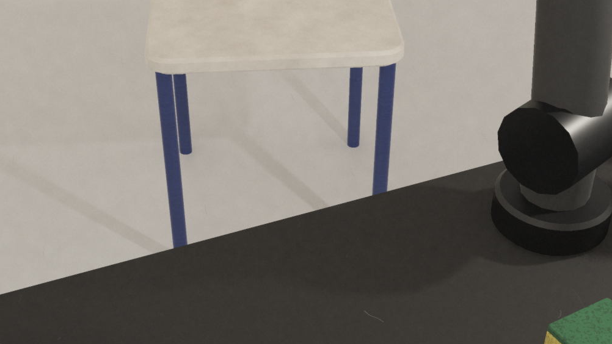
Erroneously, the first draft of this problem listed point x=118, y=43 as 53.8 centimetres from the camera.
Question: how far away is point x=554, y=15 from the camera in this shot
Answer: It's about 73.2 centimetres away.

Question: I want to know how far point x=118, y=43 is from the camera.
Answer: I'd say 259.3 centimetres.

